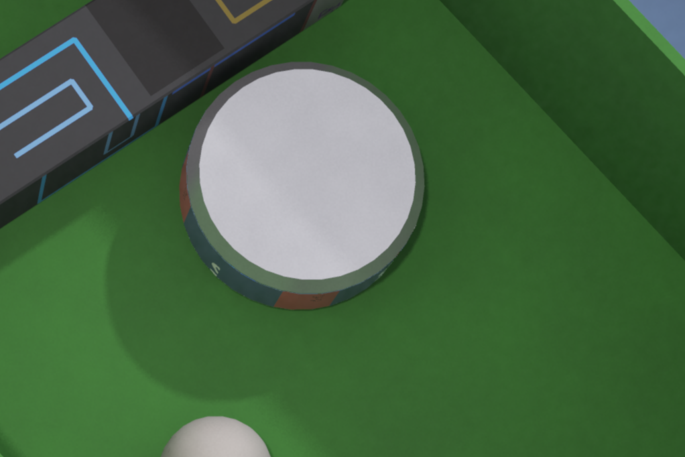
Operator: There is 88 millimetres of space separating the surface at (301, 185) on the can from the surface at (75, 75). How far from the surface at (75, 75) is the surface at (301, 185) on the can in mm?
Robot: 88
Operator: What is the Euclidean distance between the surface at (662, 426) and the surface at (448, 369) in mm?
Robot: 82
